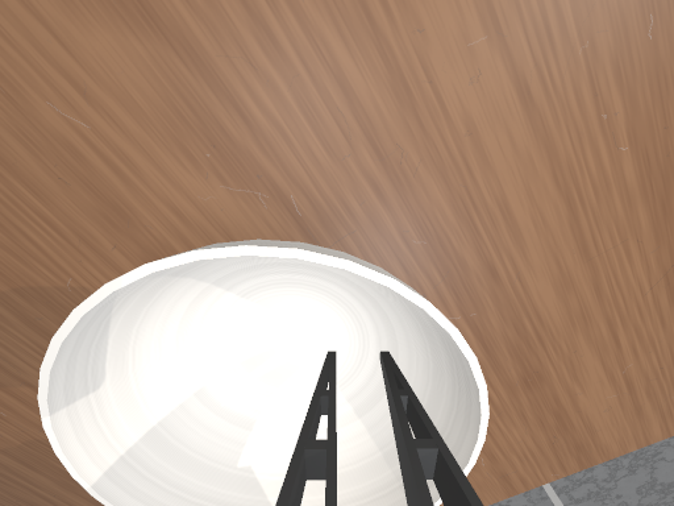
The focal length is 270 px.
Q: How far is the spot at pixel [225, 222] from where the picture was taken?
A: 0.137 metres
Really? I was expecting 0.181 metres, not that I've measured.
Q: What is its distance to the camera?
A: 0.137 metres
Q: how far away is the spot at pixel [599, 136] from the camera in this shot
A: 0.127 metres
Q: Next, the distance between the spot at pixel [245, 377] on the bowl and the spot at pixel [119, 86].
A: 0.161 metres
